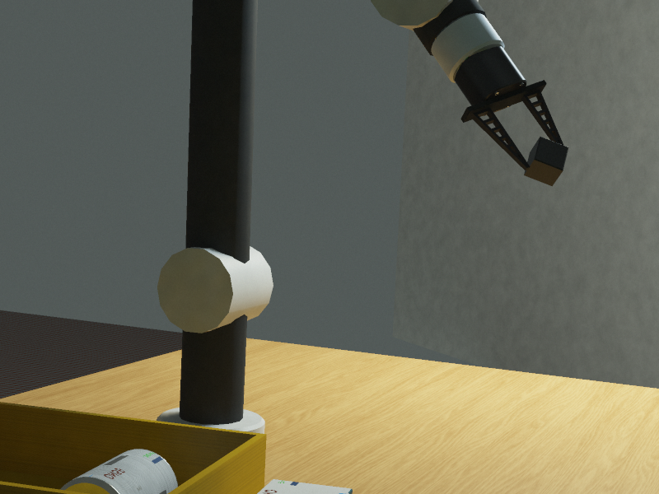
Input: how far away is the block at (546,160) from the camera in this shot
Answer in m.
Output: 1.21
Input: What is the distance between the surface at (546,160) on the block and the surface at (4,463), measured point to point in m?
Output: 0.66
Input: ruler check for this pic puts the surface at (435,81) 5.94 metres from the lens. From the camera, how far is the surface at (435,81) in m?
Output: 5.94
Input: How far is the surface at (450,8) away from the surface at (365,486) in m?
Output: 0.53
